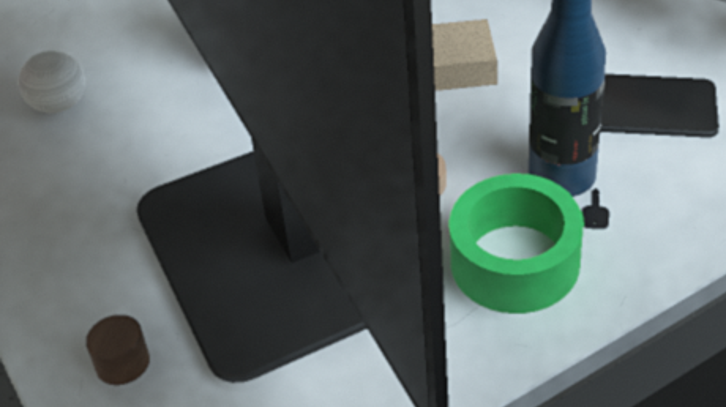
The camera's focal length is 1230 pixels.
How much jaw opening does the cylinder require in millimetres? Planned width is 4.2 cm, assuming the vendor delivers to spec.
About 38 mm.
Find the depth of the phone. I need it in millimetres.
About 1122 mm.
